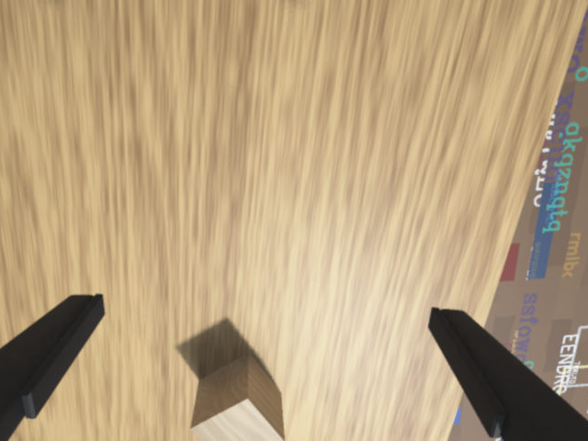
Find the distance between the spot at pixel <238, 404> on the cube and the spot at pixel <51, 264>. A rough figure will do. ~5 inches
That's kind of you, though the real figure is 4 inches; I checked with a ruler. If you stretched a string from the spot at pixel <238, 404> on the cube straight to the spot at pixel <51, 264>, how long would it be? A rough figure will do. 4 inches
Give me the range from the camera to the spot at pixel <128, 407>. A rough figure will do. ~9 inches
